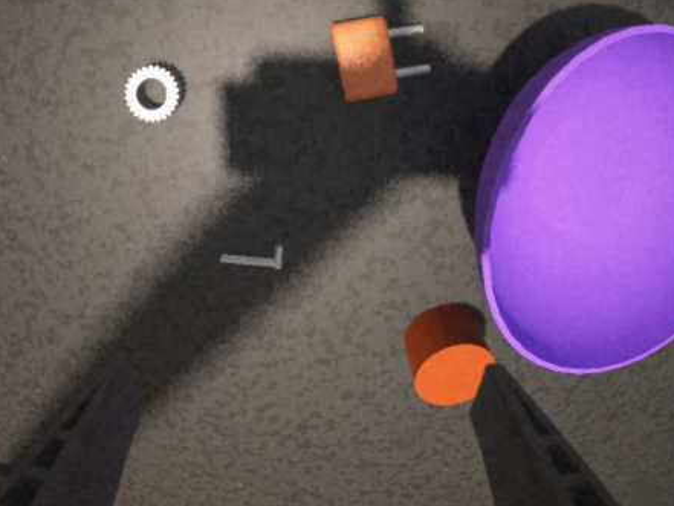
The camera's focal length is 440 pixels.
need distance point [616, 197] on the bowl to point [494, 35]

~123 mm

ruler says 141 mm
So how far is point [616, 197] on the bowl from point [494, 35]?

141 mm

